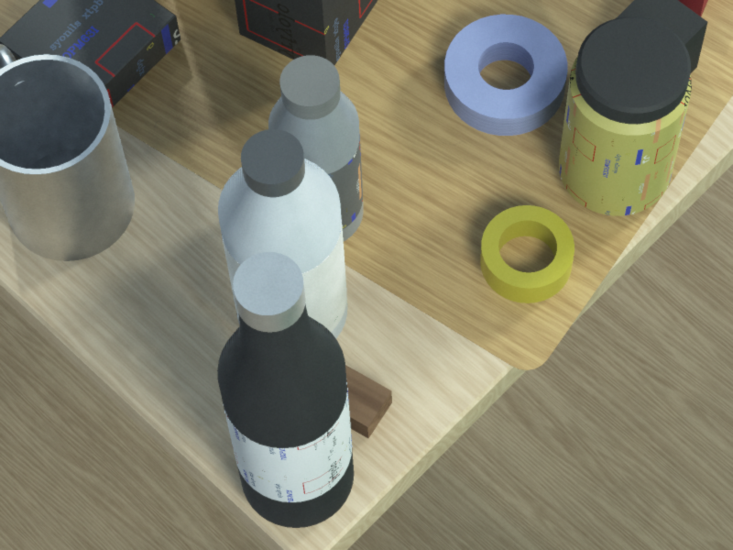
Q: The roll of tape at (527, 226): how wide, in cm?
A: My estimate is 5 cm.
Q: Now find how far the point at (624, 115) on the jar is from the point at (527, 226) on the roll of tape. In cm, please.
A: approx 10.9 cm
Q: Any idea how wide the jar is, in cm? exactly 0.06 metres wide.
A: No need to estimate: it's 6 cm.
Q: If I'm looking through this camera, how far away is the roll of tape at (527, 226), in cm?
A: It's 106.8 cm away.
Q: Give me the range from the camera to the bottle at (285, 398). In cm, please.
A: Depth: 87.3 cm.
